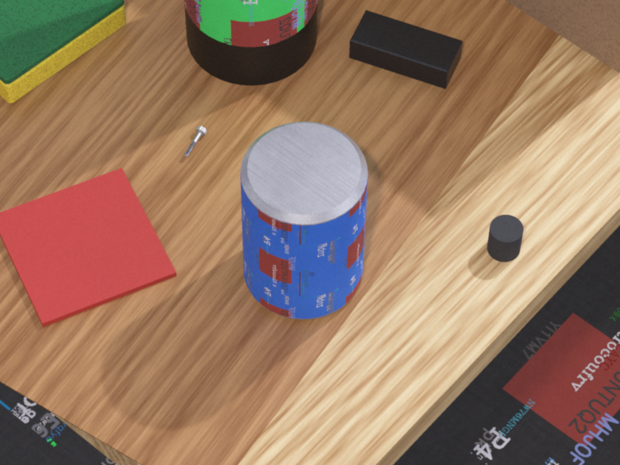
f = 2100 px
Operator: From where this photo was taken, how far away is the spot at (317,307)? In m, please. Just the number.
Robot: 1.27
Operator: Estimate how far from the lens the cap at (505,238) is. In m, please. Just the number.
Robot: 1.3
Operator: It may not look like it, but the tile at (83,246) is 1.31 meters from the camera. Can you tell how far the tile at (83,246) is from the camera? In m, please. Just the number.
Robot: 1.31
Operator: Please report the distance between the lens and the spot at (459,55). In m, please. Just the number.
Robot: 1.39
